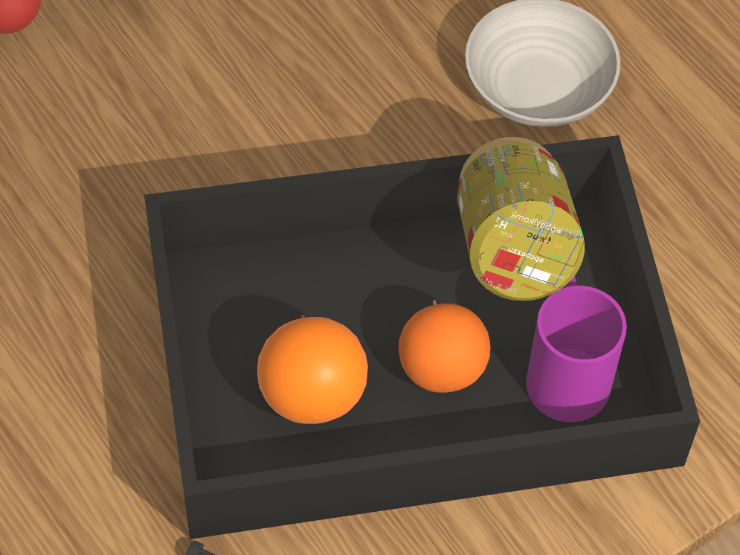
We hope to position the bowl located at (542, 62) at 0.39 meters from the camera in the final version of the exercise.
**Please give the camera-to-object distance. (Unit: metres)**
1.73

